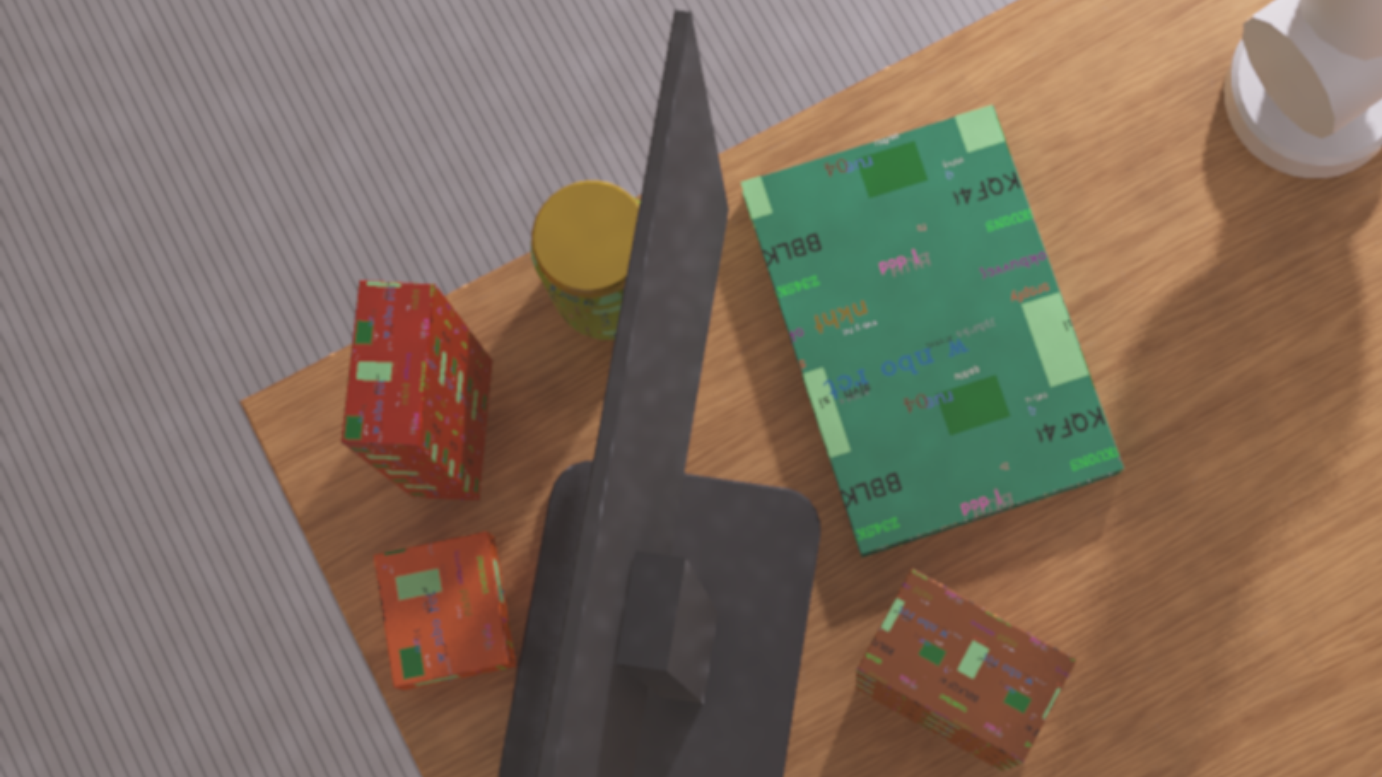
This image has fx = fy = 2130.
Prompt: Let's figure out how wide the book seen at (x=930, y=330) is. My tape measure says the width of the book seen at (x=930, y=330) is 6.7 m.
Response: I think there's been a mix-up: it looks like 6.7 inches, not 6.7 m.

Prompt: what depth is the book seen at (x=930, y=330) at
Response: 52.5 inches.

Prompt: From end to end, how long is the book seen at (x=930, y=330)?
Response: 9.9 inches.

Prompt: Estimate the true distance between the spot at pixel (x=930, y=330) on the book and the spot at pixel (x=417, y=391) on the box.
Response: 13.4 inches.

